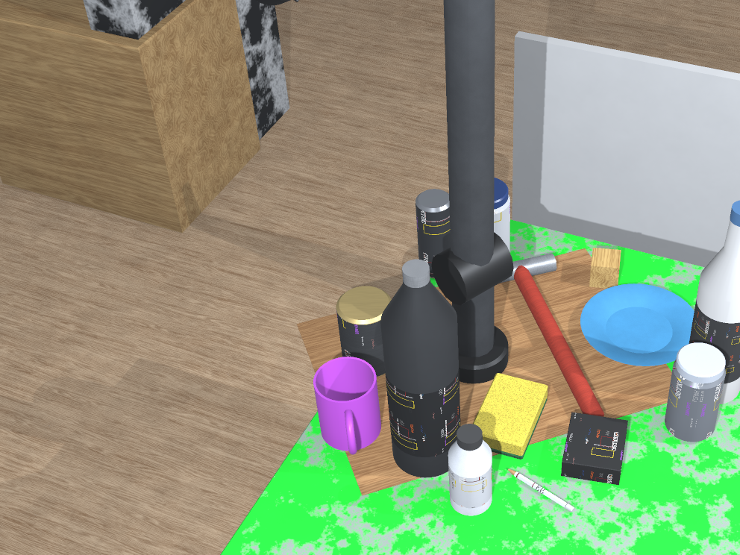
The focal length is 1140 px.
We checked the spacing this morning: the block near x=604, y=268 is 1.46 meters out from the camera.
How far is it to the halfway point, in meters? That comes to 0.73 meters.
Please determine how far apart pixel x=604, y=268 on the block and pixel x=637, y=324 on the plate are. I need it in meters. Straight line: 0.09 meters.
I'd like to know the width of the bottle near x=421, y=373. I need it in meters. 0.07 meters wide.
